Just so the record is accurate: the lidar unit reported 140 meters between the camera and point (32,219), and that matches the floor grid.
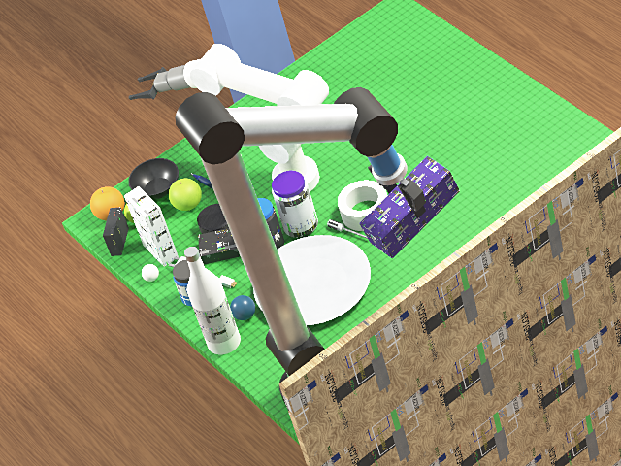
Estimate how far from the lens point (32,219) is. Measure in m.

It looks closer to 6.47 meters, so I'd double-check that 140 meters.

